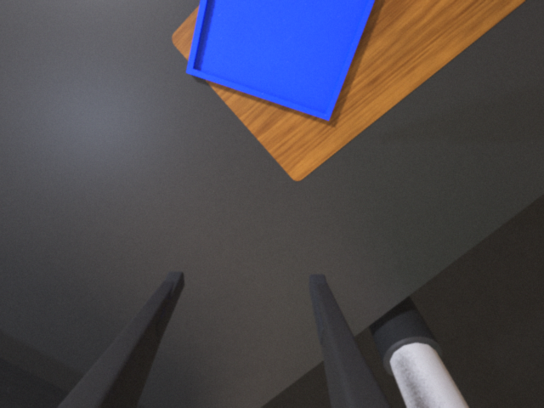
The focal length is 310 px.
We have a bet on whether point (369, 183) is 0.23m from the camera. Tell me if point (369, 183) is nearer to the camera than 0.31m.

No

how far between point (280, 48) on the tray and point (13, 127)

0.32m

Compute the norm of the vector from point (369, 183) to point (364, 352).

1.43m

